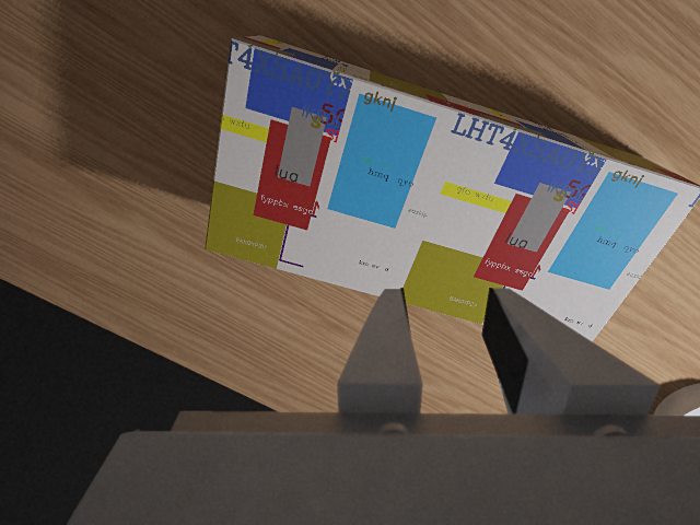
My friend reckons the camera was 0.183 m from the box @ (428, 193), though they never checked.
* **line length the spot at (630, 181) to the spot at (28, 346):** 0.689 m.
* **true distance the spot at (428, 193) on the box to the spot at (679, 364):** 0.256 m.
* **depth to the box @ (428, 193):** 0.203 m.
